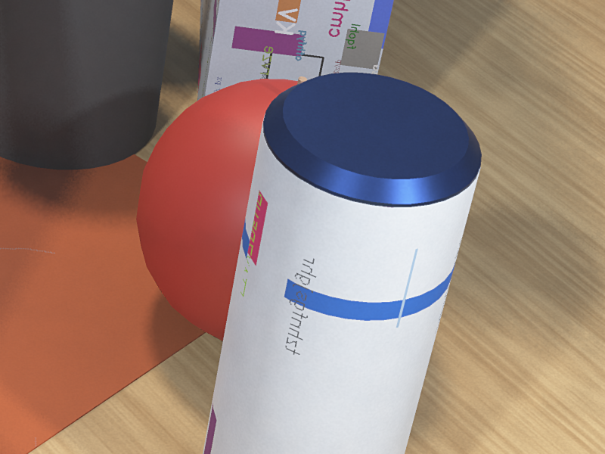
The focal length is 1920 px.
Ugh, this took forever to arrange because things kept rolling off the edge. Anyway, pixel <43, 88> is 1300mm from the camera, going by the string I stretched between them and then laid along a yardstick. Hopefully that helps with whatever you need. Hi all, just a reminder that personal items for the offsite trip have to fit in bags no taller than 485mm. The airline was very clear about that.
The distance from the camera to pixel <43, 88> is 1300mm.
